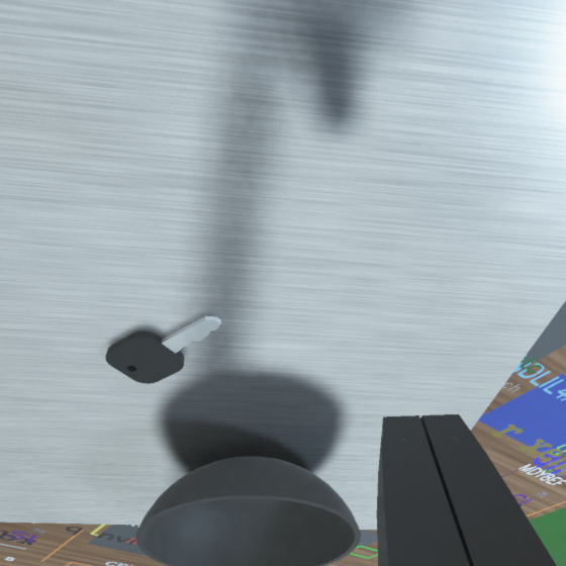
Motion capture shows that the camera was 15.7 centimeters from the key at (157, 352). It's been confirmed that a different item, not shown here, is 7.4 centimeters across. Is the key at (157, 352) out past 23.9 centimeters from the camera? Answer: no
